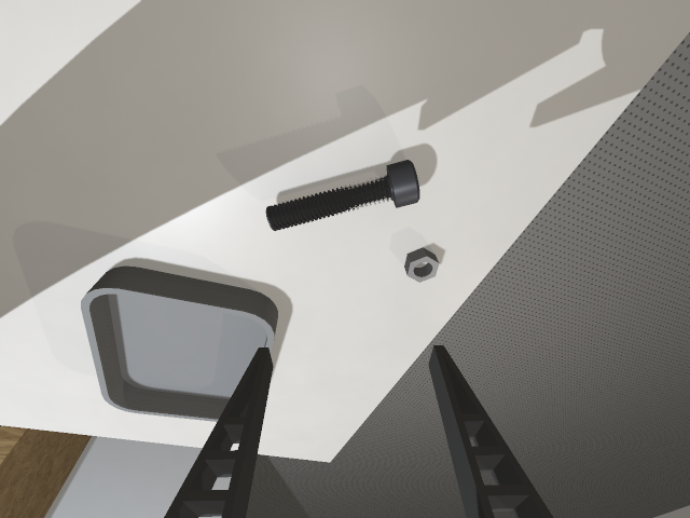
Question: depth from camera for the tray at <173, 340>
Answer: 12.9 inches

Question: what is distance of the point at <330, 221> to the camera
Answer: 10 inches

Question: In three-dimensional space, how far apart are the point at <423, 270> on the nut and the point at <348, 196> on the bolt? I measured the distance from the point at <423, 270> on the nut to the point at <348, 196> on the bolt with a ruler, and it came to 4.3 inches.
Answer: 4.3 inches

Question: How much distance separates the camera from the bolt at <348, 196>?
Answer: 8.7 inches

